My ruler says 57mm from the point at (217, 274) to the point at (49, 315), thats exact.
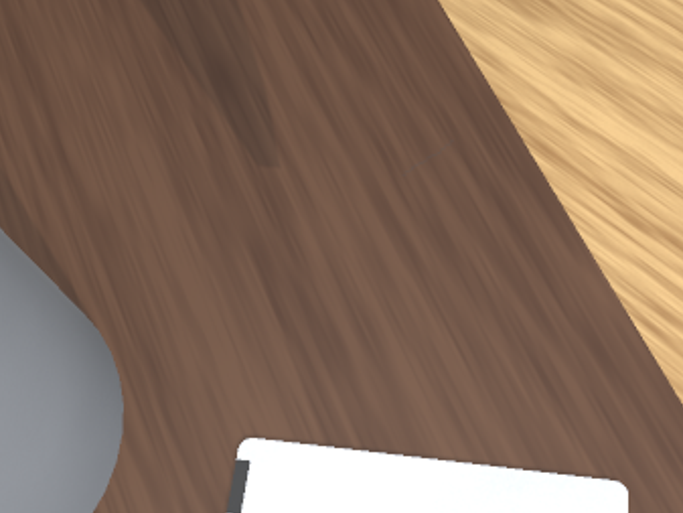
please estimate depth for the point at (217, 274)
About 262mm
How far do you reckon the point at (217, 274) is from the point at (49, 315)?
57mm
